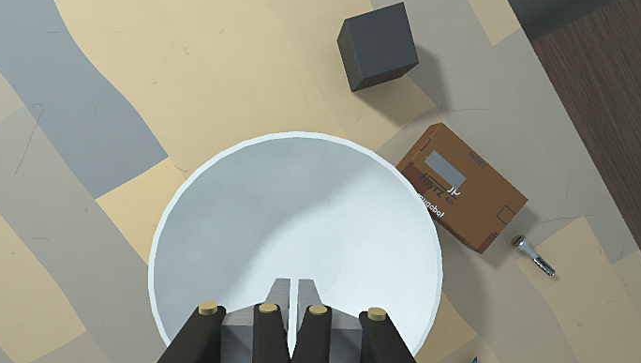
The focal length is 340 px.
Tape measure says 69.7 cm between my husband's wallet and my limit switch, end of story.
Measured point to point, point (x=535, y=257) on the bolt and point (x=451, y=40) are 16.9 cm apart.
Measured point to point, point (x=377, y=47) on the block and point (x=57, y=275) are 26.4 cm apart.
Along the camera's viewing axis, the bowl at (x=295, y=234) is 24 cm out.
